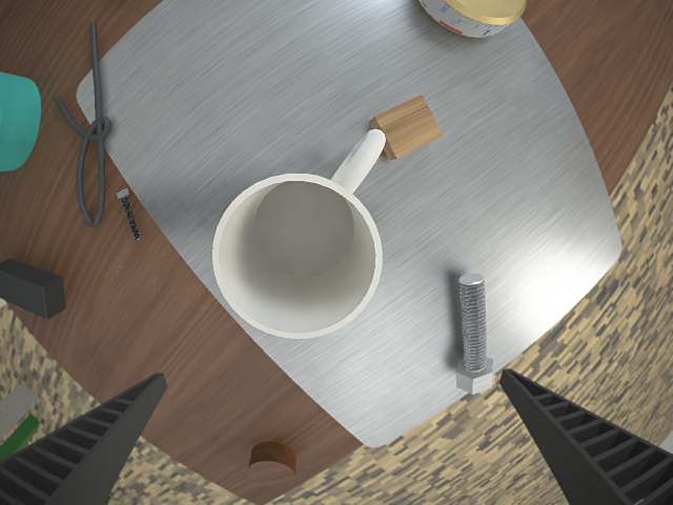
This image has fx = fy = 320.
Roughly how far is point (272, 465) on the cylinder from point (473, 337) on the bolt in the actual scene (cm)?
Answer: 21.2 centimeters
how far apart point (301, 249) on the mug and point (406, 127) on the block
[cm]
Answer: 10.7 centimeters
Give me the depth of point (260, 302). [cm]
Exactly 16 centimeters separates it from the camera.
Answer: 16 centimeters
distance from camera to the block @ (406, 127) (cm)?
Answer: 18.4 centimeters
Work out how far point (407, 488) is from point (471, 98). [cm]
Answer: 178 centimeters
